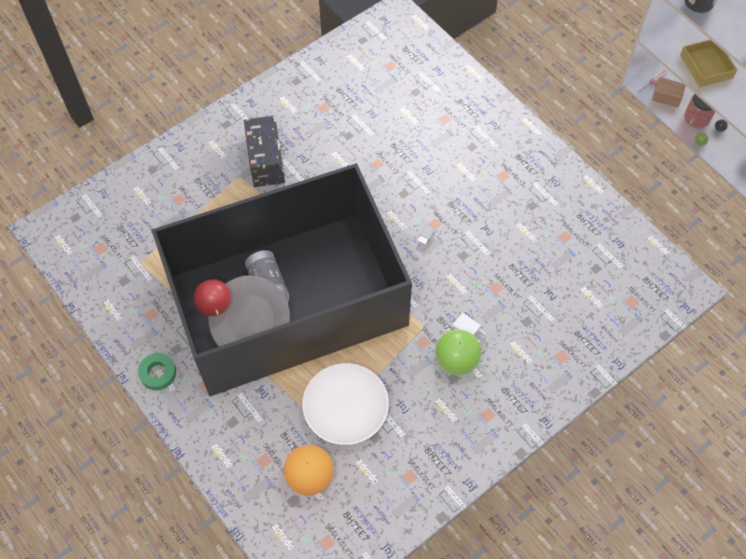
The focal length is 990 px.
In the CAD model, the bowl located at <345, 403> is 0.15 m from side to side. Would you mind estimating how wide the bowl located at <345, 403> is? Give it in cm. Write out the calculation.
True size = 15.0 cm (from the question)
No estimate is needed, so the answer is 15.0 cm.
